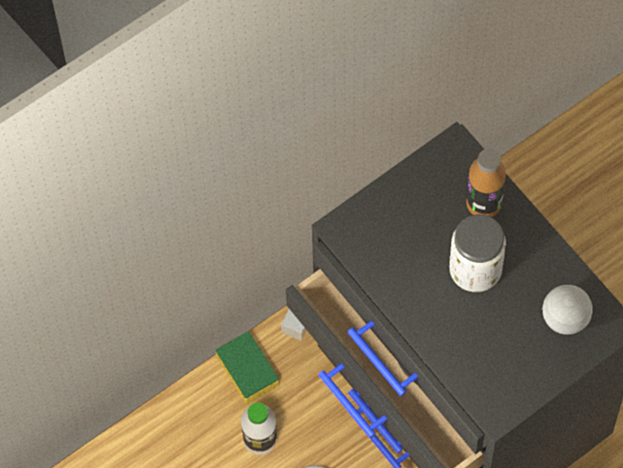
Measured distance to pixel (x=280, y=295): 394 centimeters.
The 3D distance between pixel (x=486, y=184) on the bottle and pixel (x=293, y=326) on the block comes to 47 centimeters.
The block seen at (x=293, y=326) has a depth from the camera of 325 centimeters.
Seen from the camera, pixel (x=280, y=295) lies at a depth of 394 centimeters.
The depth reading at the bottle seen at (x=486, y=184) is 287 centimeters.
